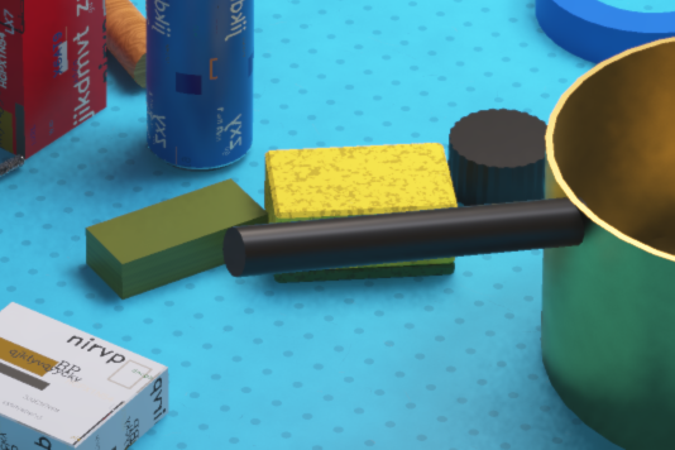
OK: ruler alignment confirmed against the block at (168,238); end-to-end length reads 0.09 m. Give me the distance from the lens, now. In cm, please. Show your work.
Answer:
Physical size = 9.0 cm (as stated)
Endpoints: (92, 267), (263, 209)
Size in pixels = √((263 − 92)² + (267 − 209)²) = 181 px
Focal length ≈ 4350 px
Distance from the camera = focal length × physical size / size in pixels = 4350 × 9.0 / 181 = 216.3 cm
